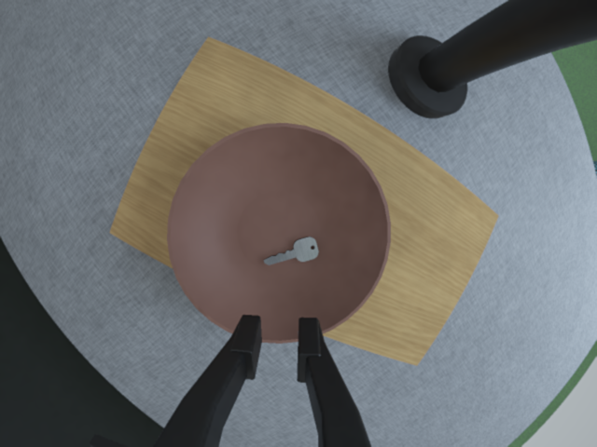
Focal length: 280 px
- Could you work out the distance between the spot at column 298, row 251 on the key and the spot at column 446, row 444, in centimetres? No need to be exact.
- 48 cm
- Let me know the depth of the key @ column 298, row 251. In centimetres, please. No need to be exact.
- 25 cm
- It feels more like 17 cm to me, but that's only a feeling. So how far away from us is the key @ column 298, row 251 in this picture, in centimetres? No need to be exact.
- 25 cm
